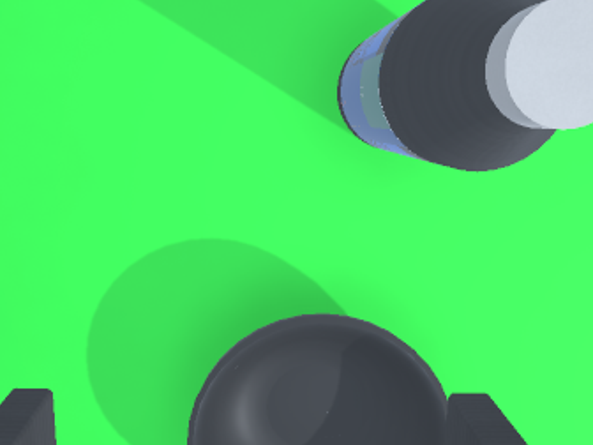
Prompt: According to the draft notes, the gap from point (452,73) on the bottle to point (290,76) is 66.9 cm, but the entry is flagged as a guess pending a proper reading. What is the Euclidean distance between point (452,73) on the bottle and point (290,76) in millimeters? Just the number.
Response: 160

